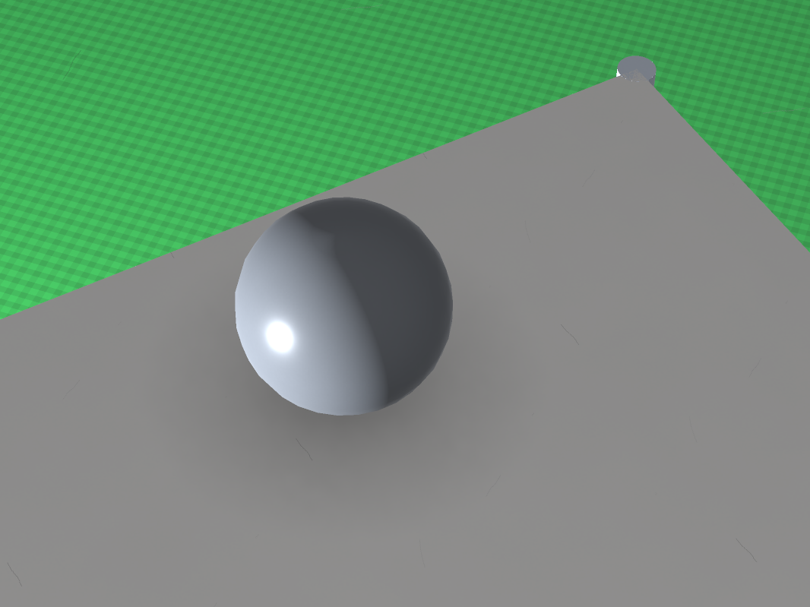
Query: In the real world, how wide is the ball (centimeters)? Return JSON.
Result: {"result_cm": 6.5}
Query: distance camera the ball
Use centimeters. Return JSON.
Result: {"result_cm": 66.7}
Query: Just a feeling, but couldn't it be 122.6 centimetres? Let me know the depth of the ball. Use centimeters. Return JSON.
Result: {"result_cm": 66.7}
